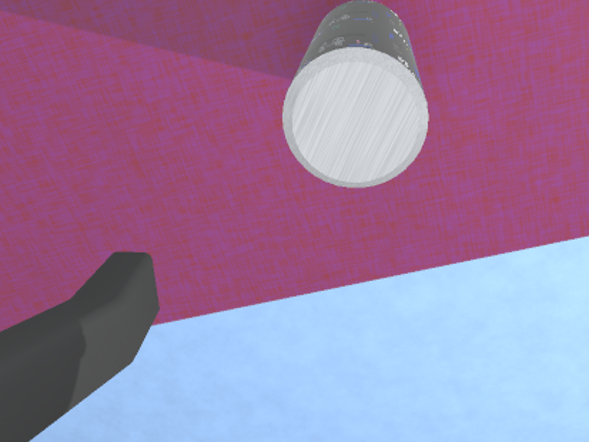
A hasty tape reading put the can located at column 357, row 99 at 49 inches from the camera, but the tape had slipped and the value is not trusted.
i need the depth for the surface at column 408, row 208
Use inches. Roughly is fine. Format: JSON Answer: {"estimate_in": 15}
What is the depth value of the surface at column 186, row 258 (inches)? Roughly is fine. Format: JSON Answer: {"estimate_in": 16}
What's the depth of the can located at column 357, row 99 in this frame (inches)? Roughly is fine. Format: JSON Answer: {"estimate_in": 8}
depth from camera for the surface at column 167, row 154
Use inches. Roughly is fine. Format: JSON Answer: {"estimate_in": 15}
